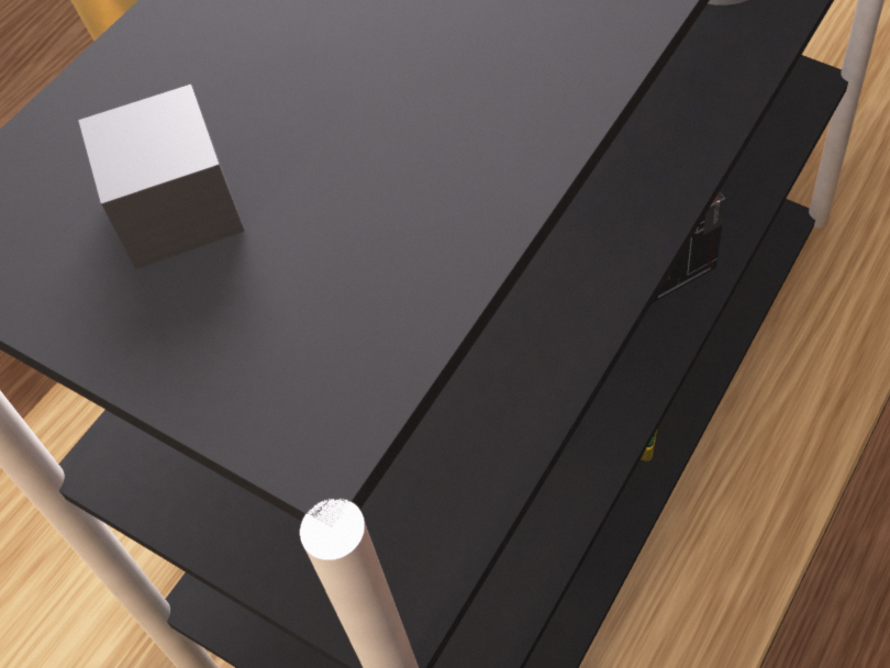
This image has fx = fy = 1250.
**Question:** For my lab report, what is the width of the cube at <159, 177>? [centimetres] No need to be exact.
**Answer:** 3

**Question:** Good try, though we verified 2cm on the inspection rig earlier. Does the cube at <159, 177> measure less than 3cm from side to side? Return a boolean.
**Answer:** true

